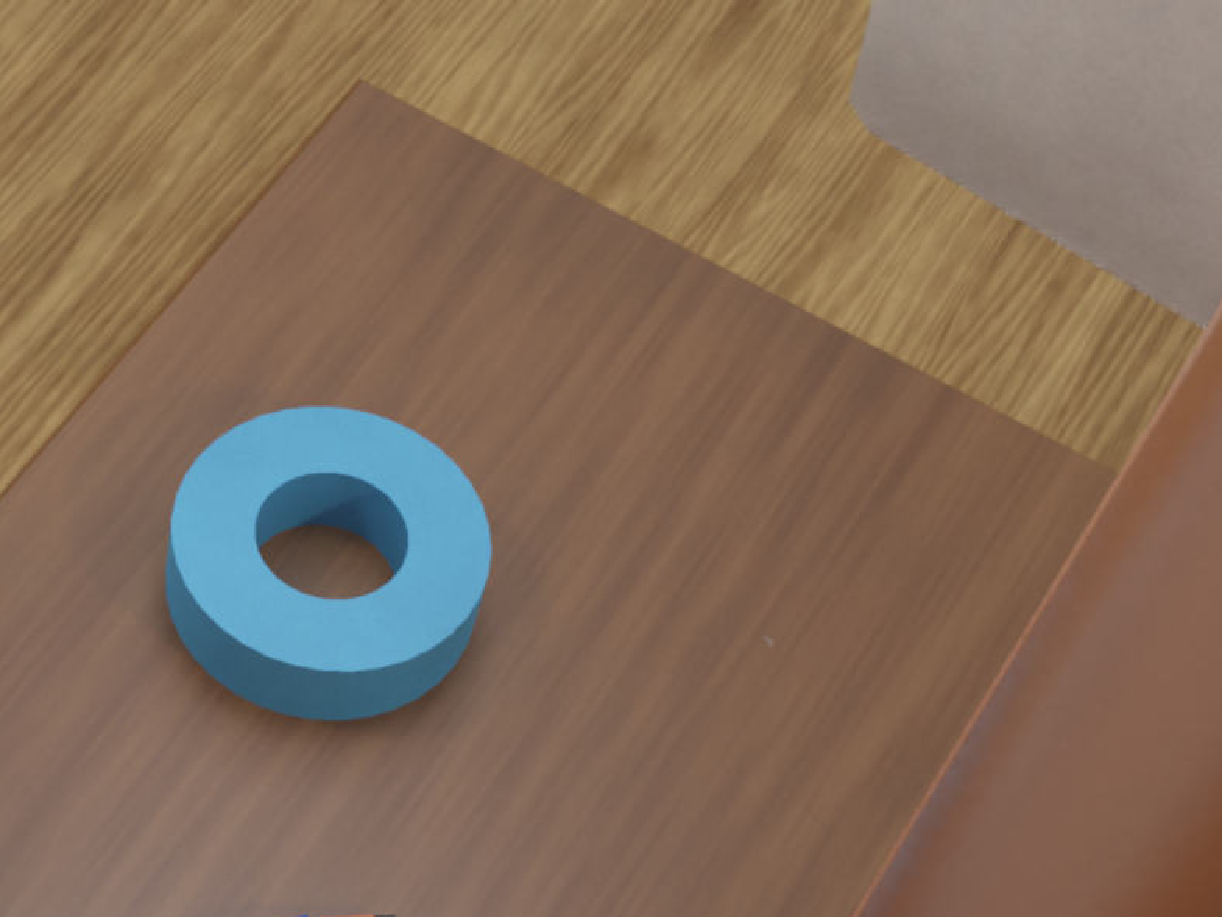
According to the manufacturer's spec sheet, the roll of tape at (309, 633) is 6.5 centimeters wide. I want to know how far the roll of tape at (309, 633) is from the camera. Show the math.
Physical size = 6.5 cm (your figure)
Edges: (170, 535), (481, 591)
Size in the image = √((481 − 170)² + (591 − 535)²) = 316 px
Focal length ≈ 2970 px
Depth = focal length × physical size / size in the image = 2970 × 6.5 / 316 = 61.1 cm
